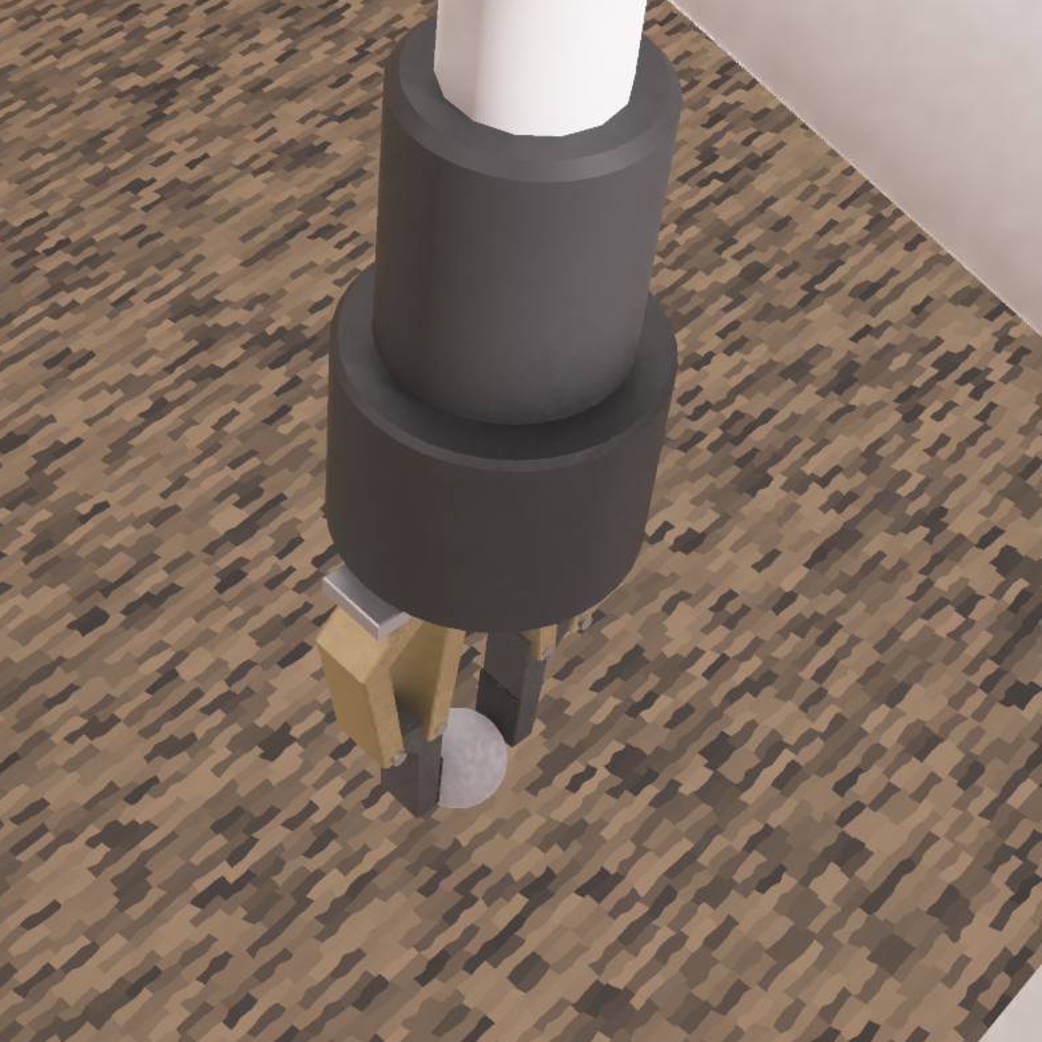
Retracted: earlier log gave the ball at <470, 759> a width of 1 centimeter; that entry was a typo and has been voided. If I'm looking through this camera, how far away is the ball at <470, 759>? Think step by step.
Real size ≈ 1.9 cm
Endpoints: (442, 757), (506, 760)
Size in the image = √((506 − 442)² + (760 − 757)²) = 64 px
Focal length ≈ 2100 px
Depth = focal length × real size / size in the image = 2100 × 1.9 / 64 = 62.3 cm
